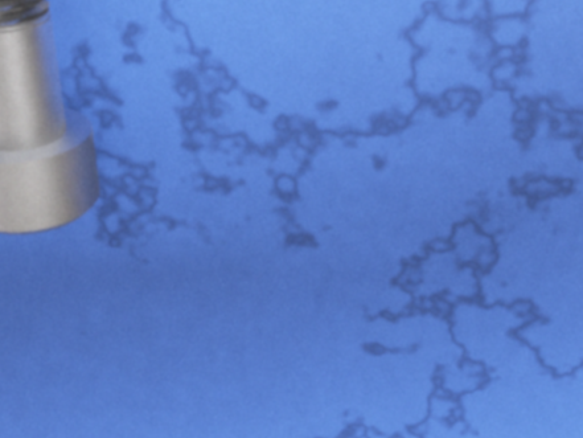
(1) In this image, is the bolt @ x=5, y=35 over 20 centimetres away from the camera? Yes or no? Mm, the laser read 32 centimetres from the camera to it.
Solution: Yes
